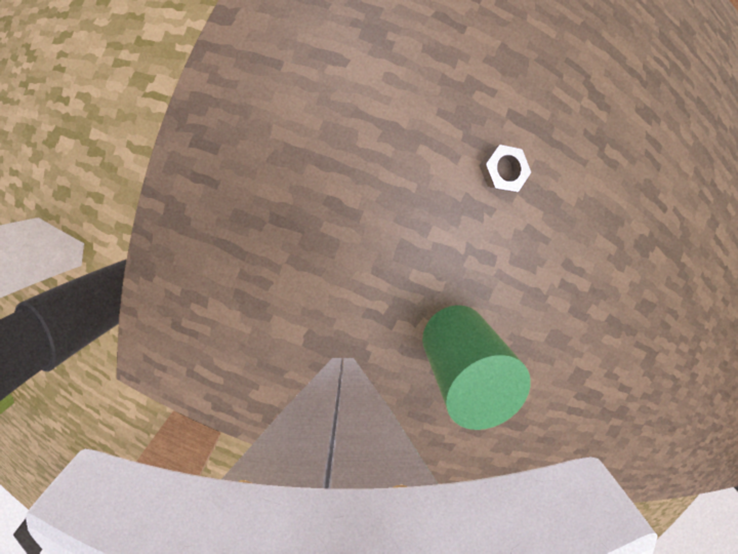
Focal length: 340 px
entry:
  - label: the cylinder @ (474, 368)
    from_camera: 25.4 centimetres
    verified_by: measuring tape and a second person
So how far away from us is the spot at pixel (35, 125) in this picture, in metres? 1.274 metres
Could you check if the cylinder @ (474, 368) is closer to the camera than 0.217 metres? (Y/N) N
